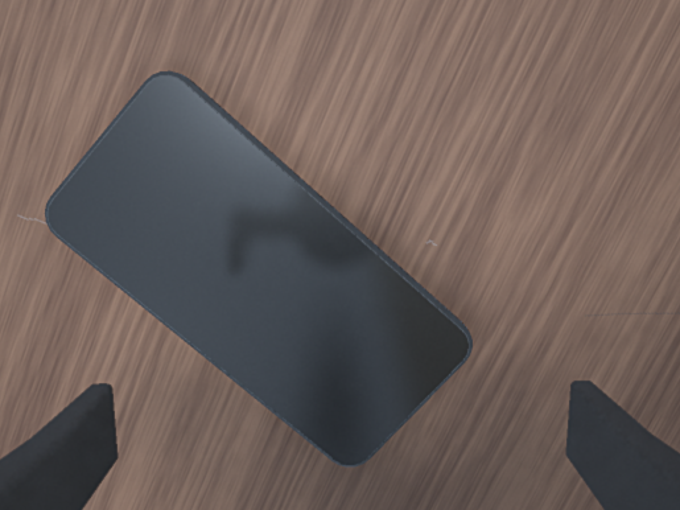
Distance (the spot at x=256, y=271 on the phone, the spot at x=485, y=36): 12.1 cm
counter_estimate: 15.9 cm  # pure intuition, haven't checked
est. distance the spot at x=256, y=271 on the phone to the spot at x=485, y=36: 12.1 cm
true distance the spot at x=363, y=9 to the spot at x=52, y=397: 19.5 cm
